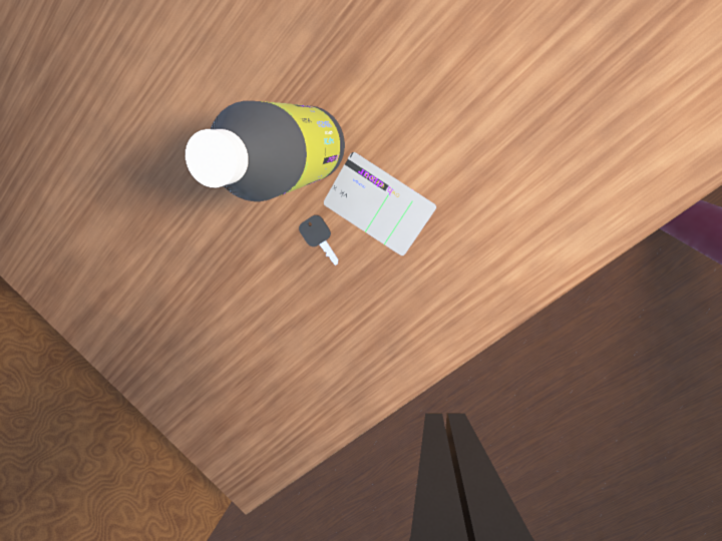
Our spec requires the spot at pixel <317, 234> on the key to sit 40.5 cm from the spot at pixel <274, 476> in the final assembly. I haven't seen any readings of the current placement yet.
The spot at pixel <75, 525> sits 52.8 cm from the camera.
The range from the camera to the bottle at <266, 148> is 26.4 cm.
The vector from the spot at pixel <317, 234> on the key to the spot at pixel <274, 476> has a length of 29.5 cm.
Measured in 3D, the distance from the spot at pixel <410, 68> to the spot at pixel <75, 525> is 61.3 cm.
